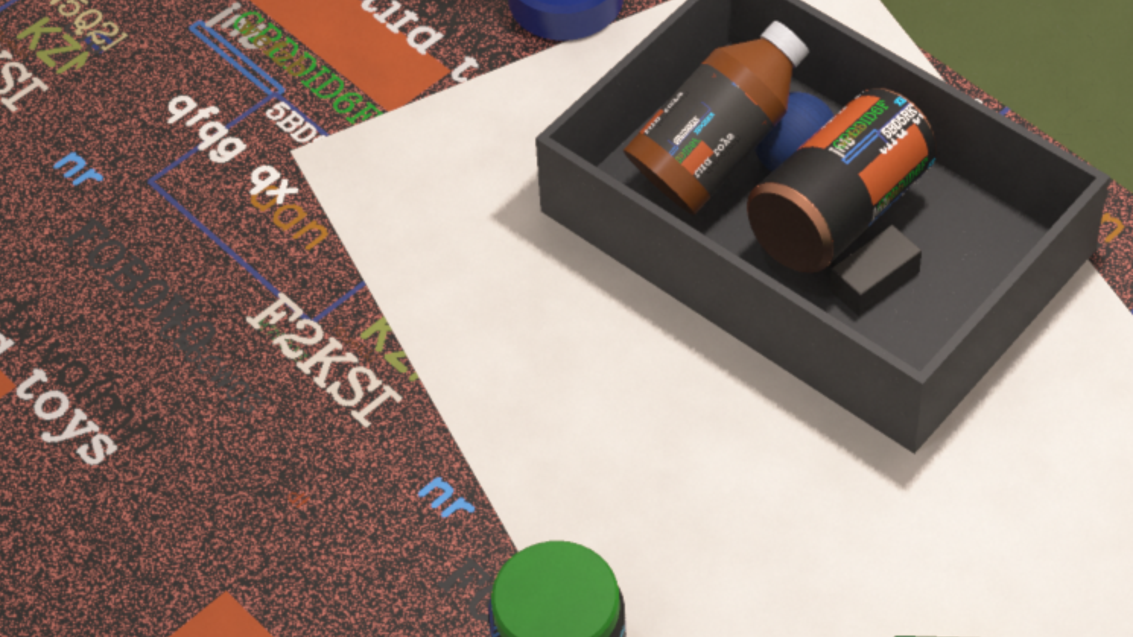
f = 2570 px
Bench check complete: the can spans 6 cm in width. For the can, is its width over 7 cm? No
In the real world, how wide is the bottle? 6 cm wide.
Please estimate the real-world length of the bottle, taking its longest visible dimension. It's 13 cm long.
